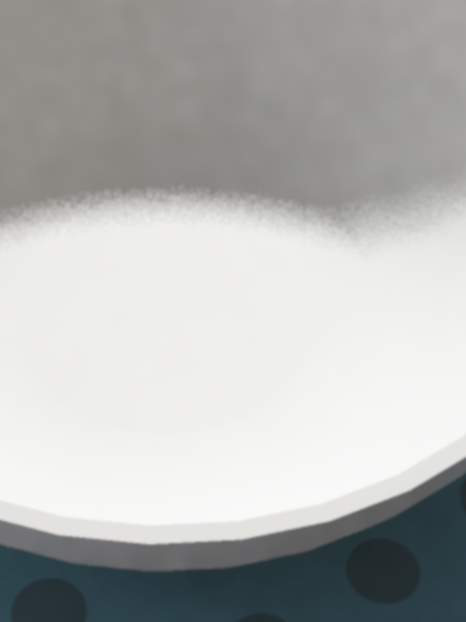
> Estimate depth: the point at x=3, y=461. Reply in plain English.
The point at x=3, y=461 has a depth from the camera of 25.2 cm.
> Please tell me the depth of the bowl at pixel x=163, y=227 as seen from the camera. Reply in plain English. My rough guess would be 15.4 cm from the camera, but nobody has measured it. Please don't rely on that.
Seen from the camera, the bowl at pixel x=163, y=227 lies at a depth of 29.1 cm.
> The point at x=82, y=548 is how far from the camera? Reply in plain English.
The camera sees the point at x=82, y=548 at a depth of 20.8 cm.
